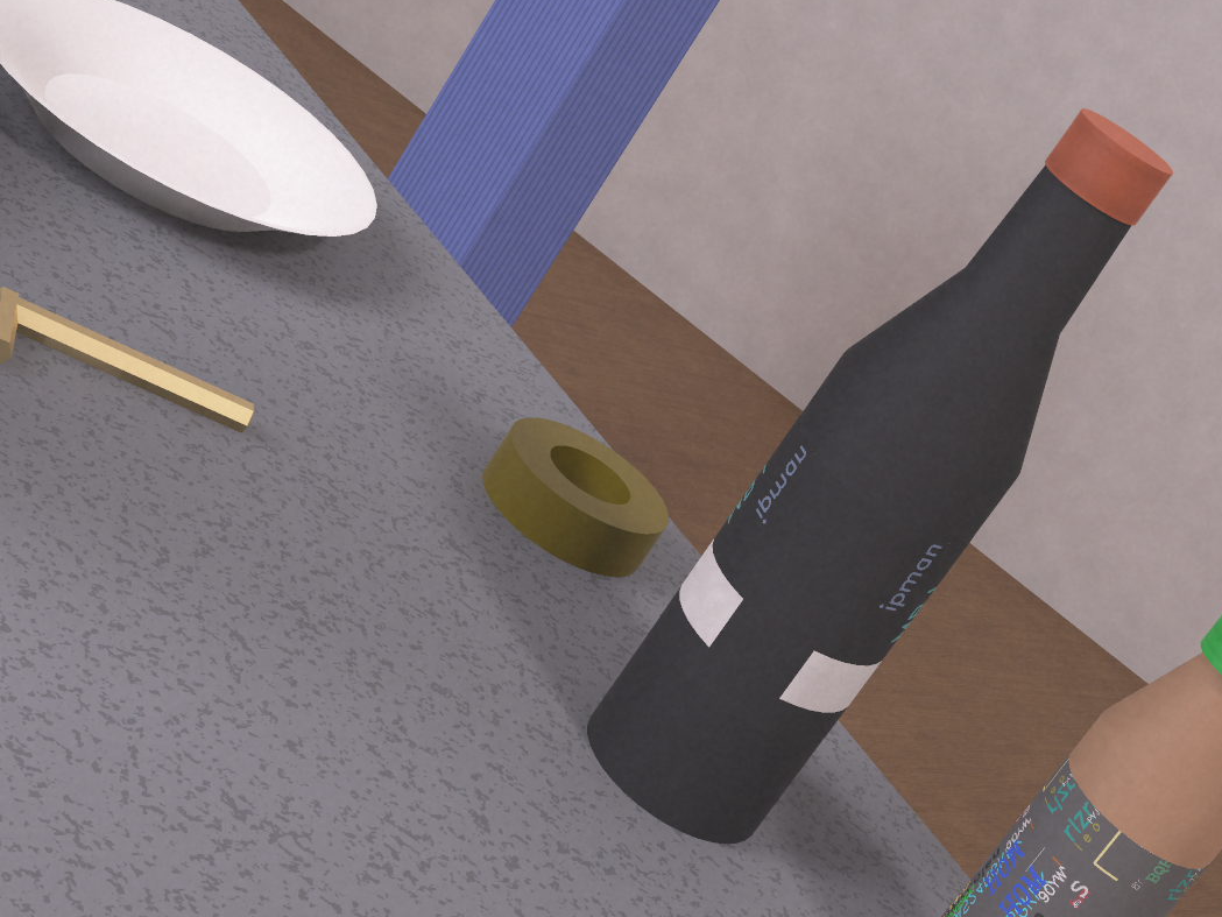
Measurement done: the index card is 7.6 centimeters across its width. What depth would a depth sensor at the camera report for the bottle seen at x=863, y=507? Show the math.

Real span ≈ 5.9 cm
Endpoints: (804, 410), (974, 535)
Span in pixels = sqrt((974 - 804)^2 + (535 - 410)^2) = 211 px
Focal length ≈ 2410 px
Depth = focal length * real span / span in pixels = 2410 * 5.9 / 211 = 67.4 cm
